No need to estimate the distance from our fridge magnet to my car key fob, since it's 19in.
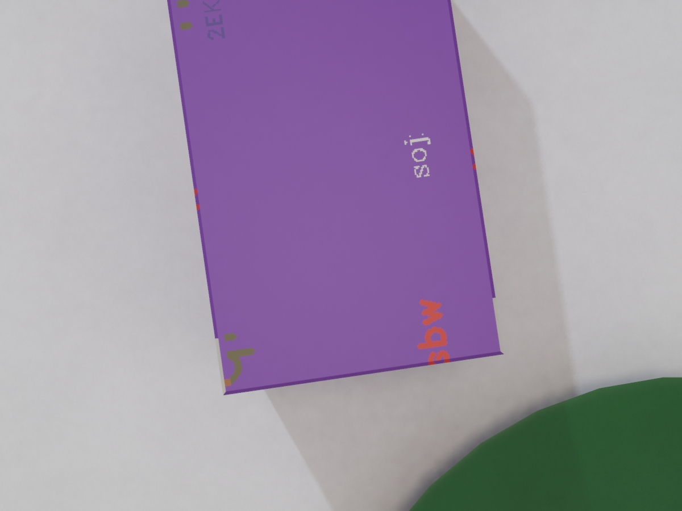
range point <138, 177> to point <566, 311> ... 5in.
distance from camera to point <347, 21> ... 9in.
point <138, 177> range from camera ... 13in.
